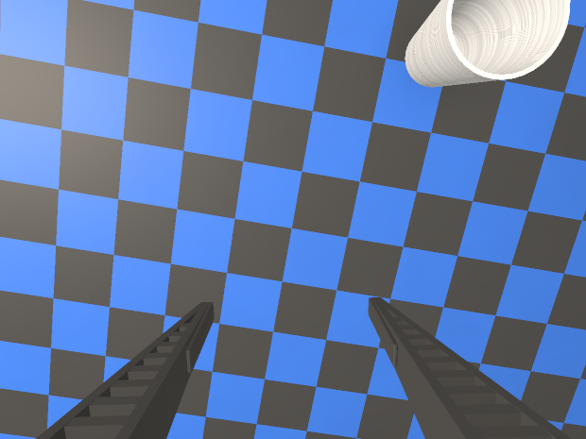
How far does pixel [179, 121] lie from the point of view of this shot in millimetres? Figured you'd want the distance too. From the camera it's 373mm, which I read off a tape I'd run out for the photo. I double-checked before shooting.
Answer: From what you told me, 373mm.
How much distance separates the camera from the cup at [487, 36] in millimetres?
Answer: That's 320mm.
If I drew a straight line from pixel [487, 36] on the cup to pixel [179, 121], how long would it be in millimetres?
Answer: It comes to 297mm.
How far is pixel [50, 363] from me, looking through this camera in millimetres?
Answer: 427mm.
